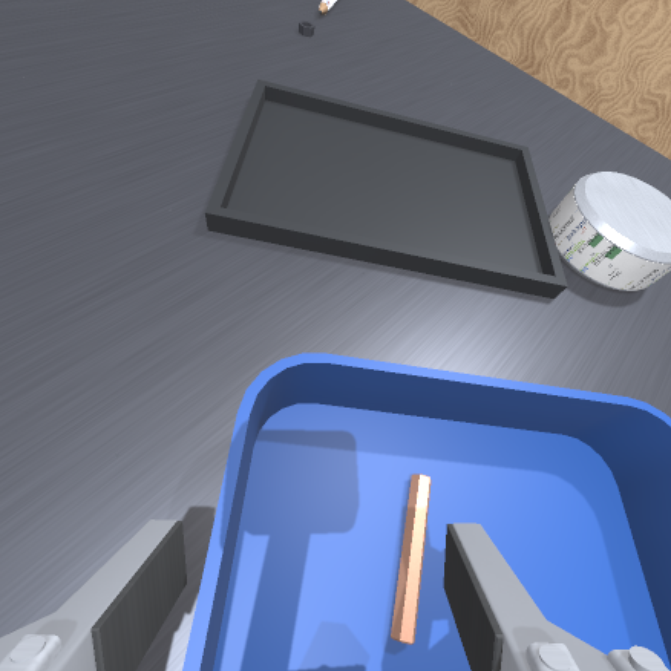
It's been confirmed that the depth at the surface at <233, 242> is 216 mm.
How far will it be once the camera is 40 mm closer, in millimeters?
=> 176 mm.
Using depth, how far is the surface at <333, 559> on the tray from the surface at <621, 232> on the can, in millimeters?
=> 248 mm.
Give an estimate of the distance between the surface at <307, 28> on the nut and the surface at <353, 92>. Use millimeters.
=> 94 mm.
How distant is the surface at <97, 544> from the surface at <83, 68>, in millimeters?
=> 318 mm.
